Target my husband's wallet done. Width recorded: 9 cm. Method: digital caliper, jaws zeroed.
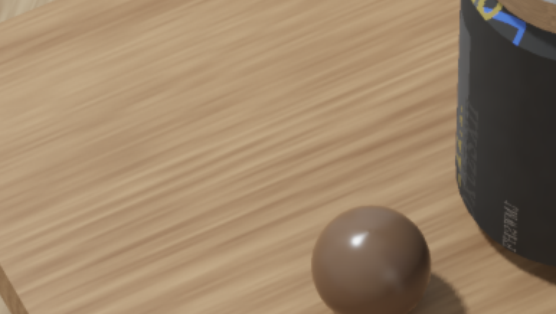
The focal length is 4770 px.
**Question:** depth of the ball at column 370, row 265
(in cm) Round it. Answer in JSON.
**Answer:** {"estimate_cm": 116}

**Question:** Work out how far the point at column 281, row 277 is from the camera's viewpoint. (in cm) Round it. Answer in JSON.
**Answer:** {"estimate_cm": 119}

